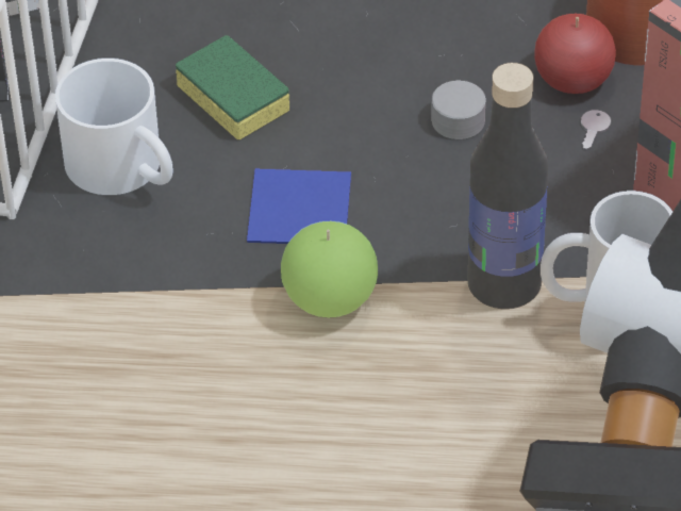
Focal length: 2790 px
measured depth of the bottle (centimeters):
213
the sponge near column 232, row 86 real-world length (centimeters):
9
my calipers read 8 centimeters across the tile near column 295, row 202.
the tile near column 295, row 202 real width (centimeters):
8
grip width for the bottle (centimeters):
6
